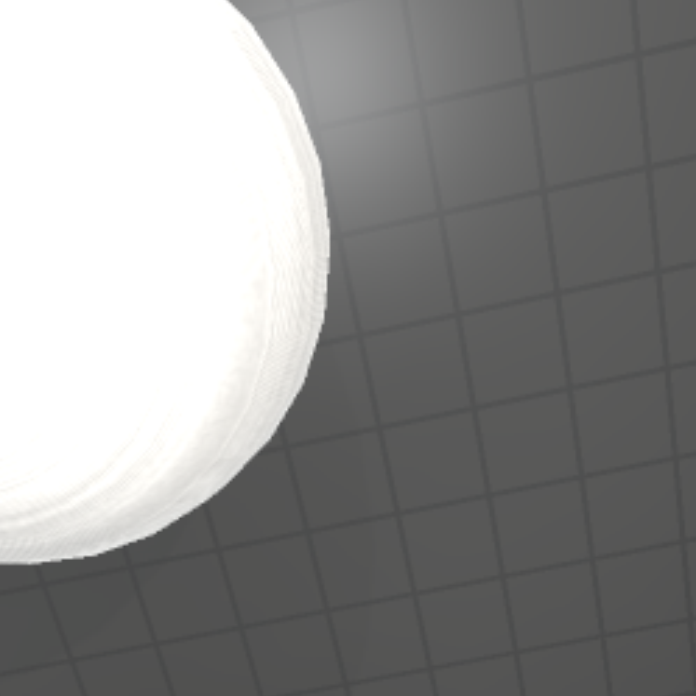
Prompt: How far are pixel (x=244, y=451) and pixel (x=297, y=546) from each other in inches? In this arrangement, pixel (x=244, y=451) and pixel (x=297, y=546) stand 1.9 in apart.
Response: 1.9 in

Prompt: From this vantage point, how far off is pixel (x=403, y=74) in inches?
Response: About 4.7 in

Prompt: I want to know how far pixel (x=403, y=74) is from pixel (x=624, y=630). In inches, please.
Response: About 3 in

